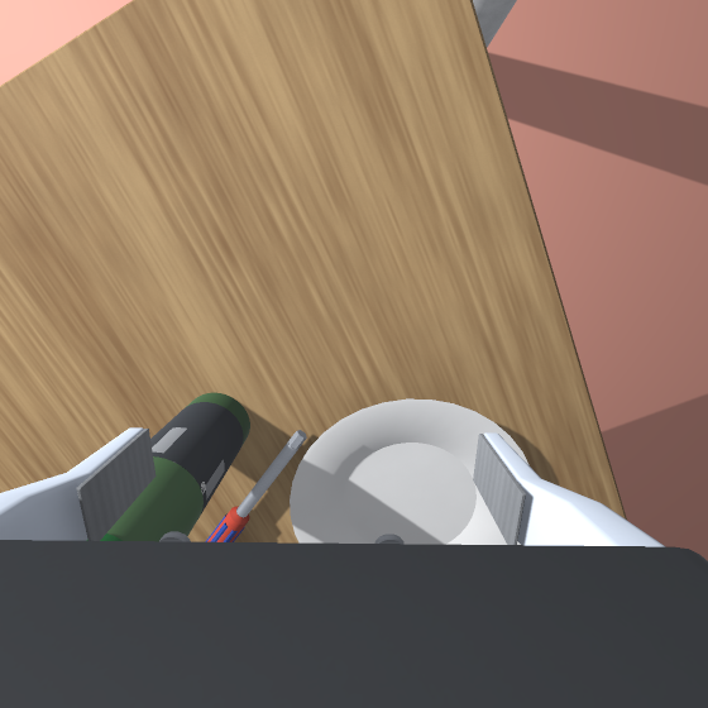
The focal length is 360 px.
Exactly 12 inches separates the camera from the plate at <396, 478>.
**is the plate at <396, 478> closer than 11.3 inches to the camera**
No

